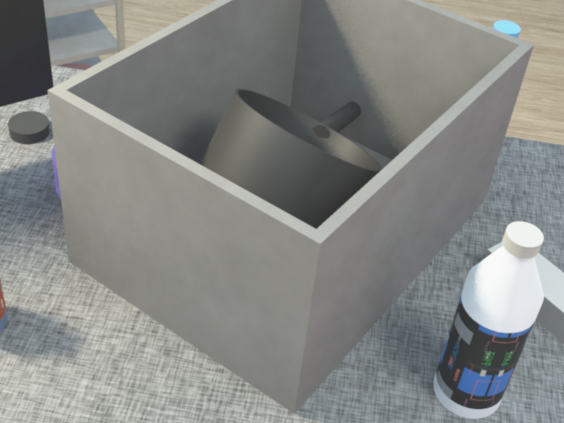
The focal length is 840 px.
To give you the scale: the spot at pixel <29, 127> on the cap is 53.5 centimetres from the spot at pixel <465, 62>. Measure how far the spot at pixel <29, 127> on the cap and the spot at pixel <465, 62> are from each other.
53.5 centimetres
